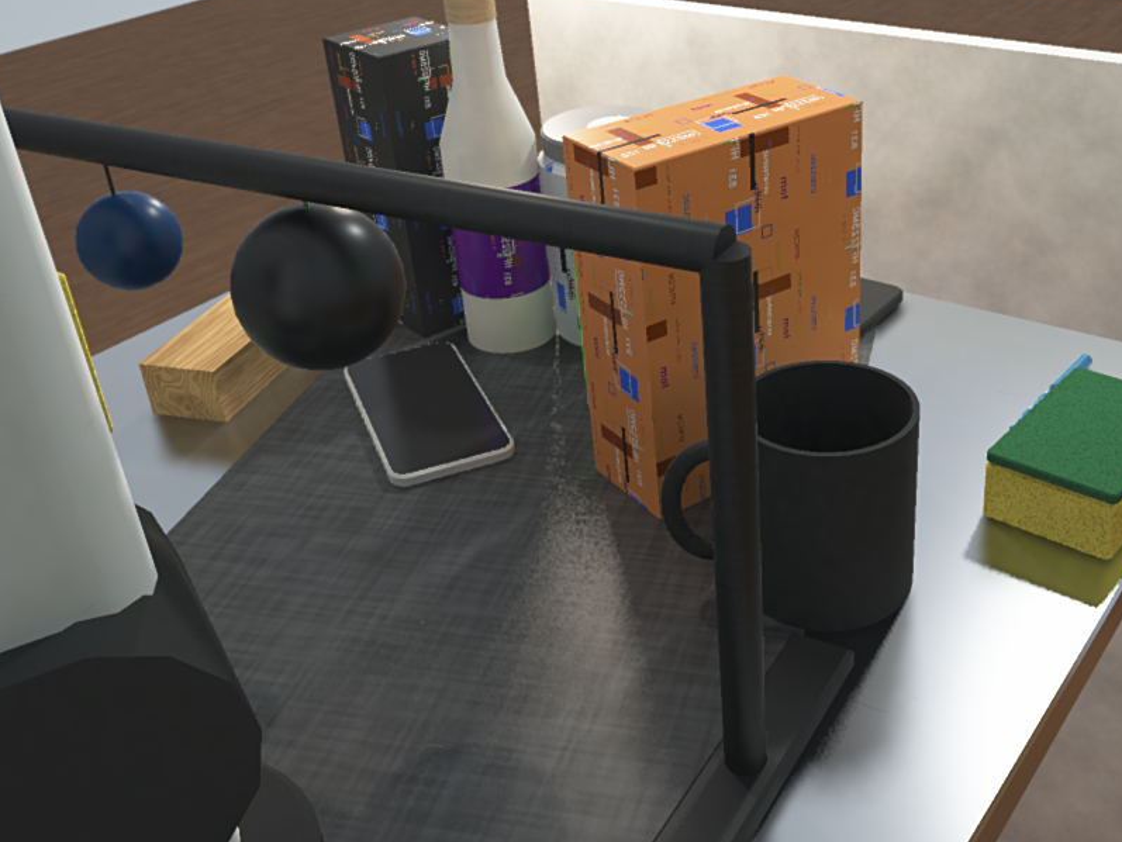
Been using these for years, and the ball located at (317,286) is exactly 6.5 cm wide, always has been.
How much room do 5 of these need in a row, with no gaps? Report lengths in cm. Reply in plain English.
Going by the figure you gave, it's 32.5 cm.
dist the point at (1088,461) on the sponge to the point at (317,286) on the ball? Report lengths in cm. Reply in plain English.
38.8 cm
